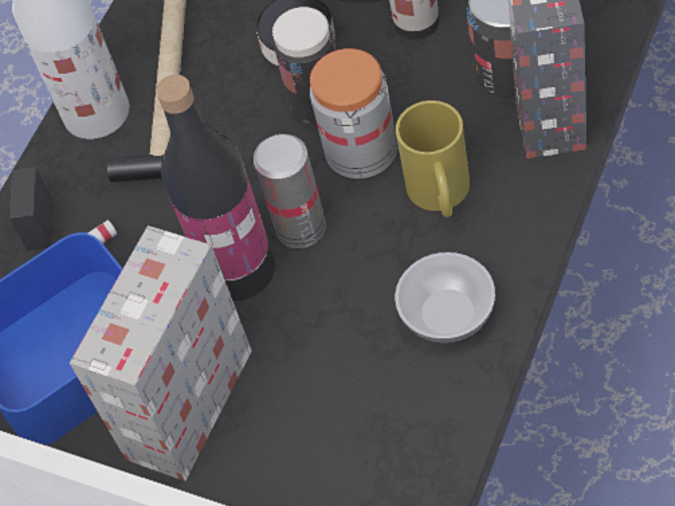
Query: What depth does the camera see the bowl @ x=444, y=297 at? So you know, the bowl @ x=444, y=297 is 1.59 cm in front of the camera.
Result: It looks closer to 1.59 meters, so I'd double-check that 1.59 cm.
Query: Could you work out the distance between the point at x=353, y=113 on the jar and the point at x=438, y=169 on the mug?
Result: Close to 0.1 meters.
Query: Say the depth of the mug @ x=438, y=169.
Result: That's 1.57 meters.
